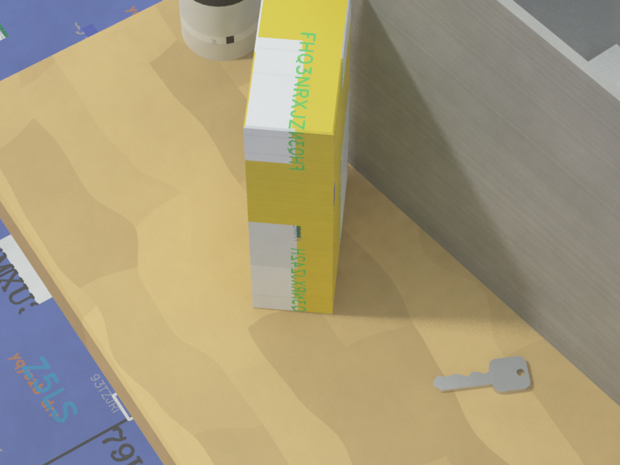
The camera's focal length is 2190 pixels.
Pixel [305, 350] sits 108.6 centimetres from the camera.
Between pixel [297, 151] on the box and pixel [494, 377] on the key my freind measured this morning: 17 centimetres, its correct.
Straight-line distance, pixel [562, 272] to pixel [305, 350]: 13.6 centimetres.
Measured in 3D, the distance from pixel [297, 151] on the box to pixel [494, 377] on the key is 17 centimetres.
